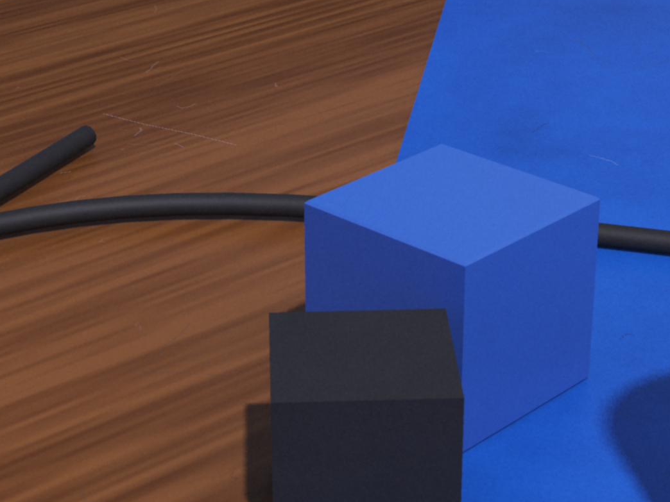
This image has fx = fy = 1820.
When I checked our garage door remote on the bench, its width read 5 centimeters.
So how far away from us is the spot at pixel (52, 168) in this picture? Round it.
Around 55 centimeters.
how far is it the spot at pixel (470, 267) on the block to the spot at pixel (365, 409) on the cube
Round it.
Approximately 5 centimeters.
